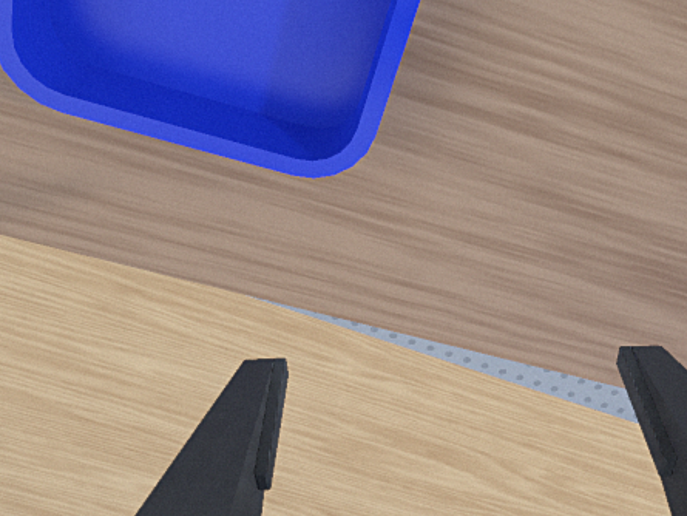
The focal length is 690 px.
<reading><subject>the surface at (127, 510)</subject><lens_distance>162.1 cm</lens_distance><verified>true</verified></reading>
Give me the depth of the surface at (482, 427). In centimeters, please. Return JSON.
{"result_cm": 141.3}
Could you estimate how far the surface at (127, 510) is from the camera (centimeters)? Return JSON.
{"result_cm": 162.1}
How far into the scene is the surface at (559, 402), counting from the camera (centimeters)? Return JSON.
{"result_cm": 136.2}
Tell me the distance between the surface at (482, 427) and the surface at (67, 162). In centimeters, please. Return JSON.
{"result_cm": 127.2}
